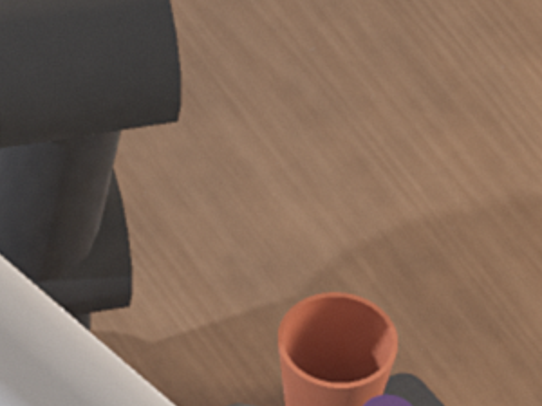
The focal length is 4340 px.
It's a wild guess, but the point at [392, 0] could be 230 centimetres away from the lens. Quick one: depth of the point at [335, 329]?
The z-distance from the camera to the point at [335, 329] is 255 centimetres.

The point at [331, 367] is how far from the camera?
The point at [331, 367] is at a depth of 257 centimetres.

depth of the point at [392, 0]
The z-distance from the camera to the point at [392, 0] is 279 centimetres.

